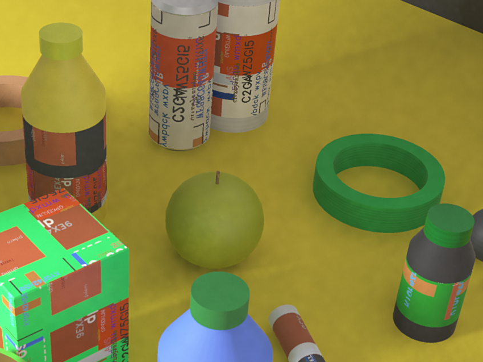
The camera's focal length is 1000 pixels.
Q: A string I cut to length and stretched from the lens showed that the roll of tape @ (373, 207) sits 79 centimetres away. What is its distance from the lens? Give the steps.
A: Depth = 79.0 cm (as stated)
Answer: 79.0 cm
